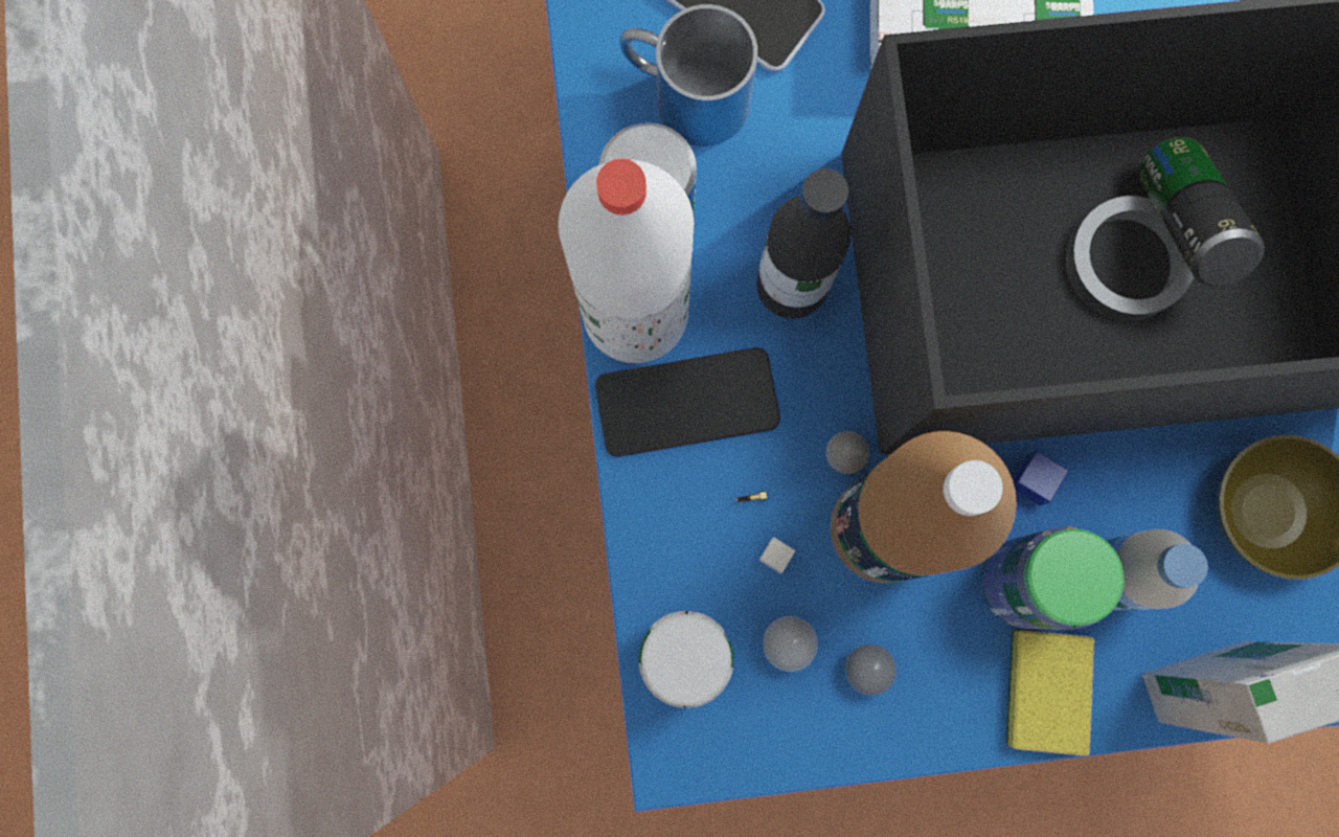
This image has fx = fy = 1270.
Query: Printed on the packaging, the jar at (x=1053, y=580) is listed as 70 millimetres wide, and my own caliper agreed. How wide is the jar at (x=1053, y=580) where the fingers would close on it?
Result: The jar at (x=1053, y=580) measures 70 millimetres across.
